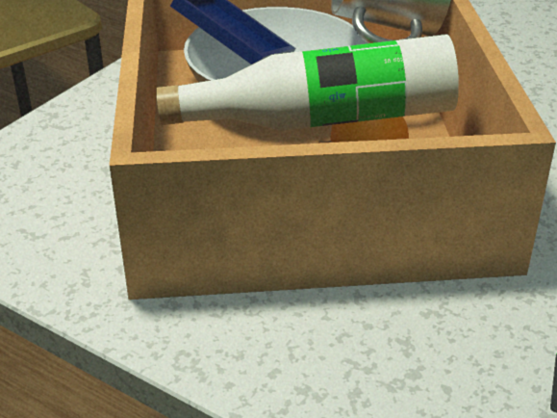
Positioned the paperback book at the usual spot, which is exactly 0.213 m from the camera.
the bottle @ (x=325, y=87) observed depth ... 0.673 m
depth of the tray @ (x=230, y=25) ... 0.869 m
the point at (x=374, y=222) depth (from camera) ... 0.629 m
